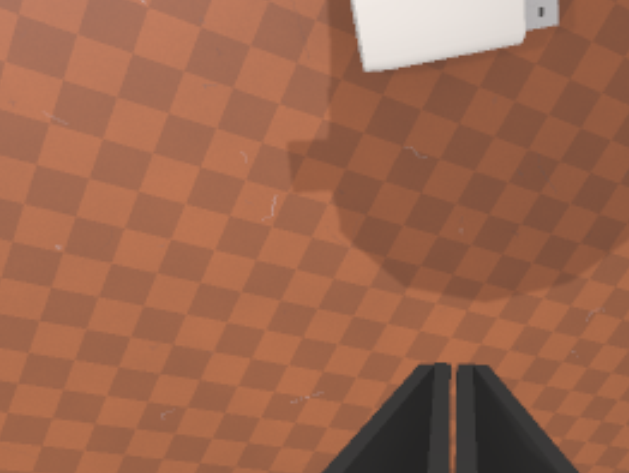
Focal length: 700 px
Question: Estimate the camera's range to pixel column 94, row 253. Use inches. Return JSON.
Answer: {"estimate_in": 7.3}

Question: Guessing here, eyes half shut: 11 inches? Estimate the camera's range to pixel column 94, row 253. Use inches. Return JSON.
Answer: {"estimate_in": 7.3}

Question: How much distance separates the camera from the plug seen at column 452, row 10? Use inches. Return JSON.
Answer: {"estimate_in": 5.8}

